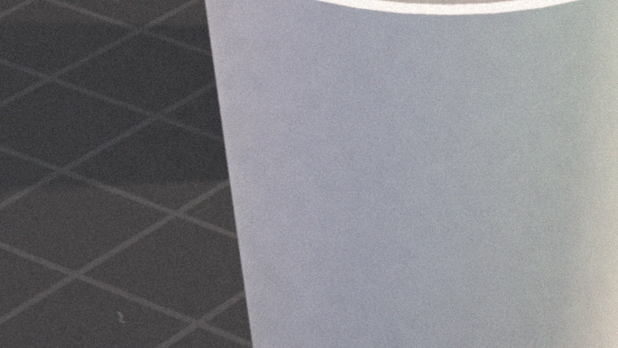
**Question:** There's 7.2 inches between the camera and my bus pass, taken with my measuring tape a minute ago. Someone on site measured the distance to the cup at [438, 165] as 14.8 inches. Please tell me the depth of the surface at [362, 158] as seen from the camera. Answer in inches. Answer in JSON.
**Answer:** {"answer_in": 14.9}

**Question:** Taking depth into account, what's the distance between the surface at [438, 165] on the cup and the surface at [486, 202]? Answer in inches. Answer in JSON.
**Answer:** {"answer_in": 0.3}

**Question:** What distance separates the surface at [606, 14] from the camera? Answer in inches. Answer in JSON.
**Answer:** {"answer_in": 14.6}

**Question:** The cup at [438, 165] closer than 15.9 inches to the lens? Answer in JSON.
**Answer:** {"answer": true}

